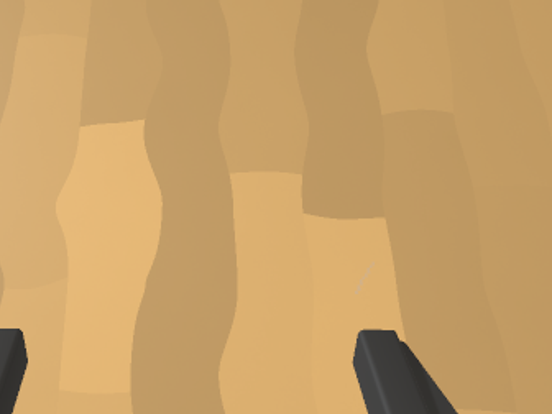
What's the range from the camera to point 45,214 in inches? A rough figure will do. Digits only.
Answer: 6
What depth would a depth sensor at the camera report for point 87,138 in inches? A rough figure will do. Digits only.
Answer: 6
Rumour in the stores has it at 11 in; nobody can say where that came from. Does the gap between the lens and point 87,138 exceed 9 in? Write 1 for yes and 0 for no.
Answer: 0
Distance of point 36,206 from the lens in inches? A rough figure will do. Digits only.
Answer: 6
